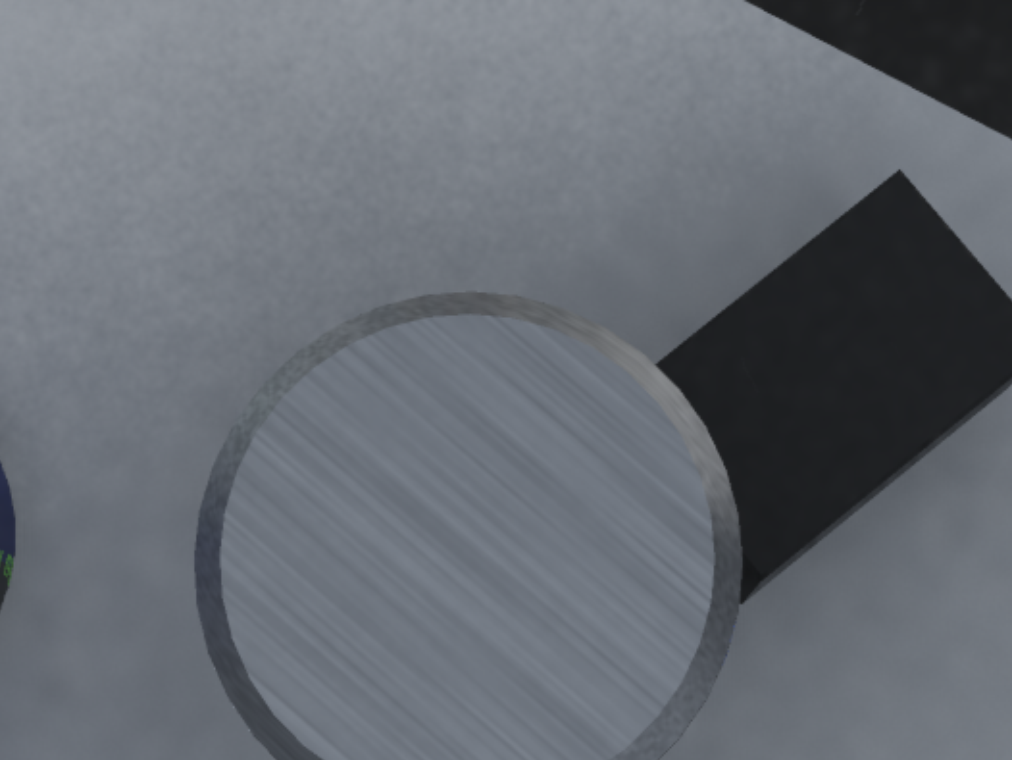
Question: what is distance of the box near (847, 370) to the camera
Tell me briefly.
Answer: Around 0.408 metres.

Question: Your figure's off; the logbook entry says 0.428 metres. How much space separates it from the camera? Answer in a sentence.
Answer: That's 0.428 metres.

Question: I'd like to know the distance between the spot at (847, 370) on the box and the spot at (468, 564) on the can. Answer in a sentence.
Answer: I get 0.105 metres.

